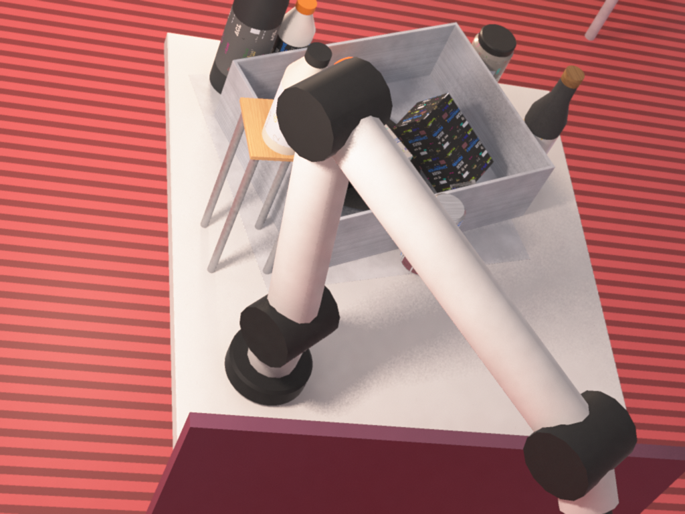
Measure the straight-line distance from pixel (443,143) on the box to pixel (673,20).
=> approximately 2.14 m
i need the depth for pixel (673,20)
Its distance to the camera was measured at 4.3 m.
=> 4.3 m
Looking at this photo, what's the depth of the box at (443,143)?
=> approximately 2.2 m
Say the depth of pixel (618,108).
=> approximately 3.97 m
